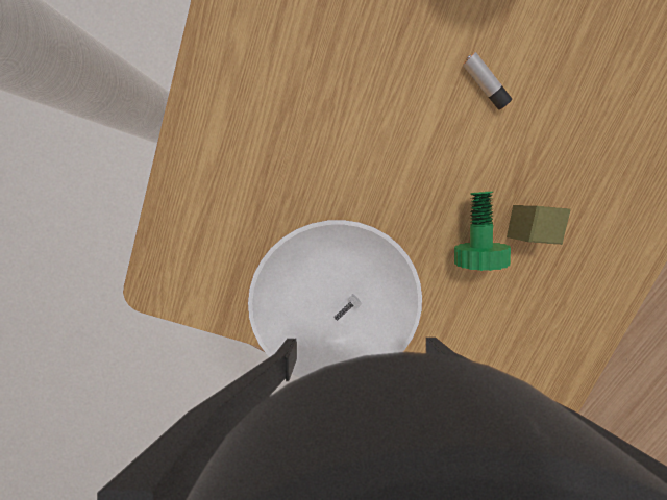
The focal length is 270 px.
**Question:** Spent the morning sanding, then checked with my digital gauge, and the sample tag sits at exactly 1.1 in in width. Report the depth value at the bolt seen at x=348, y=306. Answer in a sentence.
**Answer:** Measured from the camera, the bolt seen at x=348, y=306 is 8.6 in away.

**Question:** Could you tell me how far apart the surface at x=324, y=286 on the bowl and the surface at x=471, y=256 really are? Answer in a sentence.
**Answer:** A straight line from the surface at x=324, y=286 on the bowl to the surface at x=471, y=256 would be 4.5 in long.

